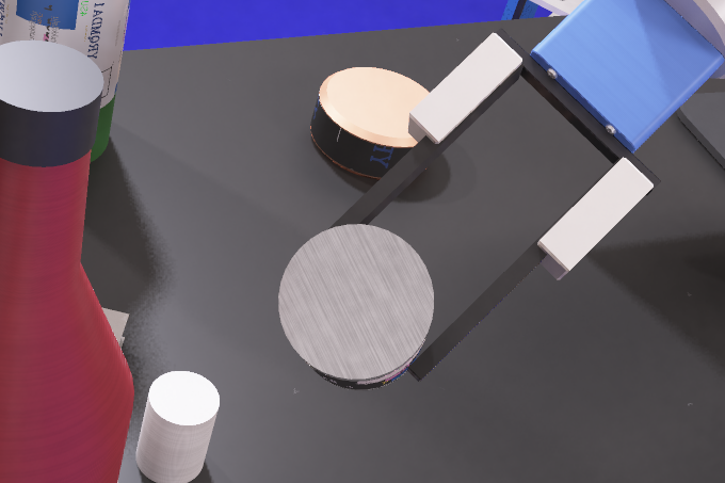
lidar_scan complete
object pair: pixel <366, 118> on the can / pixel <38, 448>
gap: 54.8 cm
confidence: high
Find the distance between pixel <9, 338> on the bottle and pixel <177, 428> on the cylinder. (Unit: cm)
27.4 cm
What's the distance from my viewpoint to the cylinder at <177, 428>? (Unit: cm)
65.8 cm
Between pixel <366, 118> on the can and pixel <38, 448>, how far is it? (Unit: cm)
54.8 cm
